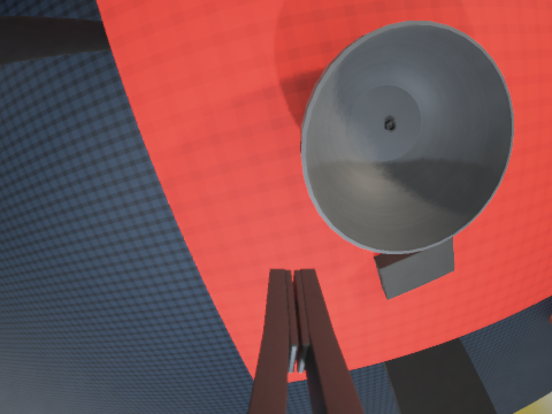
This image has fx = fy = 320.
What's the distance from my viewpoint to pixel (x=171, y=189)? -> Approx. 29.7 cm.
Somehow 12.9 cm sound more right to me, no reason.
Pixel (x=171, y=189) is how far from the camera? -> Approx. 29.7 cm.
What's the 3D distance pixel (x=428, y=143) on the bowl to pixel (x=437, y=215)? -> Approx. 7 cm.
